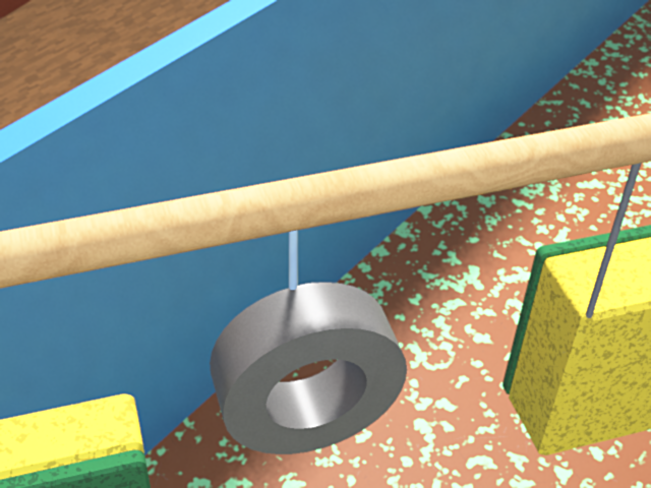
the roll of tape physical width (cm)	5.5
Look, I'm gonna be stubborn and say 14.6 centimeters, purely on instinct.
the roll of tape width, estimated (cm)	5.5
